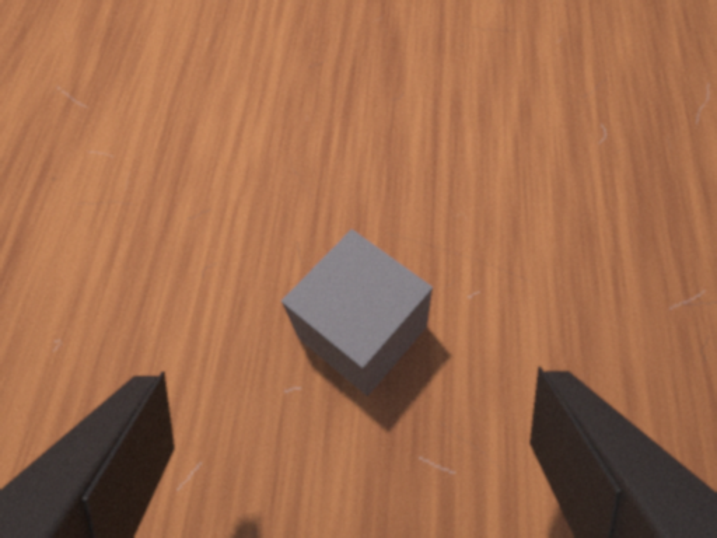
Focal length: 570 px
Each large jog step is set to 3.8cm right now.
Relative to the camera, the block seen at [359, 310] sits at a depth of 13cm.
